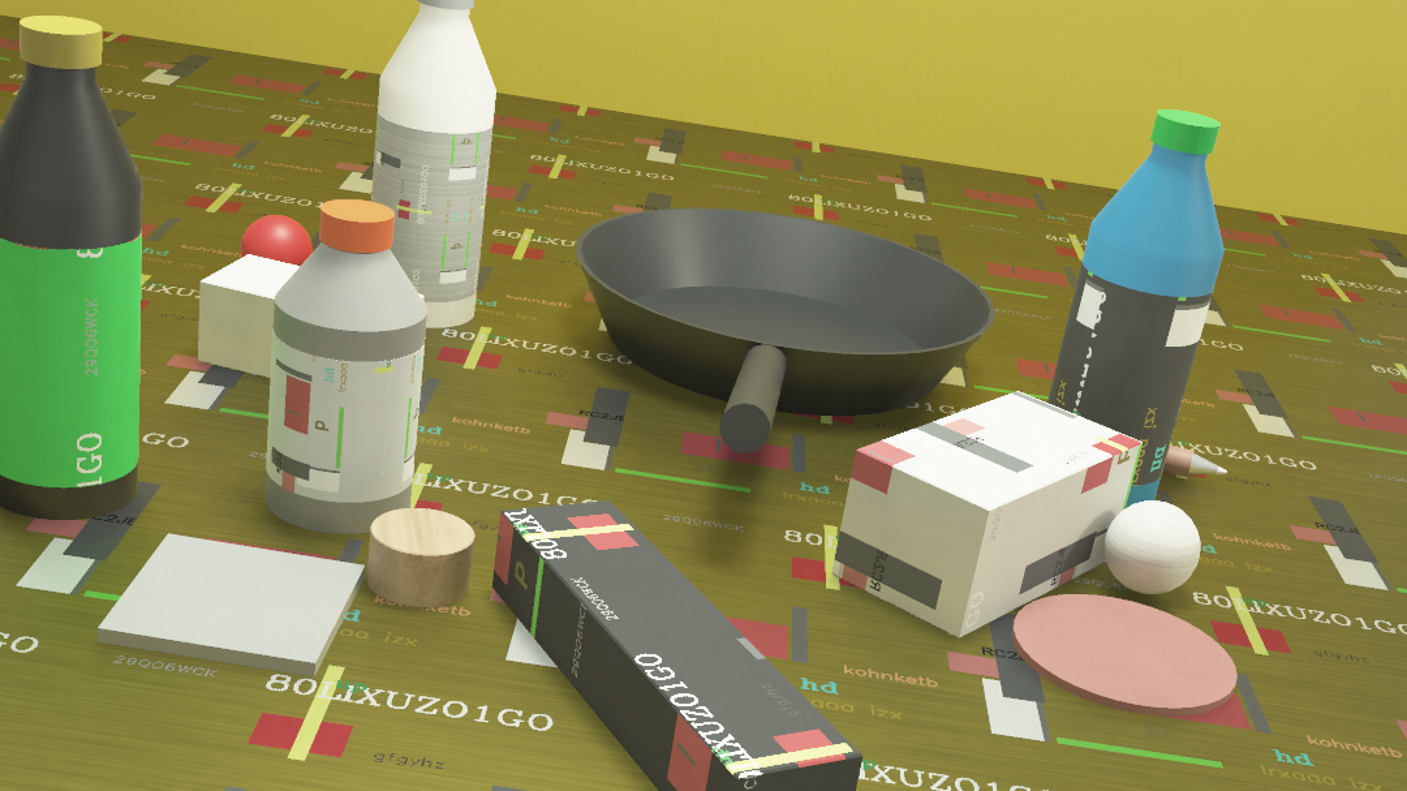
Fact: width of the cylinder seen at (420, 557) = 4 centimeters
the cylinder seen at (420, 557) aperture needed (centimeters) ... 4
